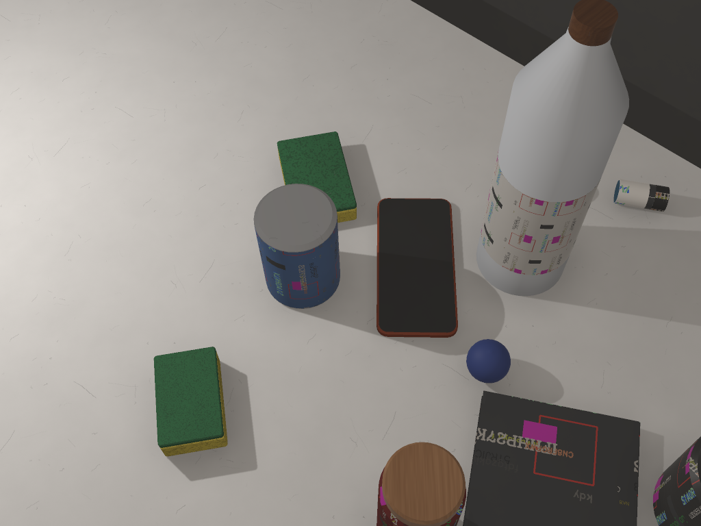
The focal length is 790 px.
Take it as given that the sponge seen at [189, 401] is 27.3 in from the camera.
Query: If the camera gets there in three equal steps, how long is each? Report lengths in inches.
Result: Going by the figure you gave, it's 9.1 in.
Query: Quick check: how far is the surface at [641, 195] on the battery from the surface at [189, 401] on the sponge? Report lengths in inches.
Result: 19.4 in
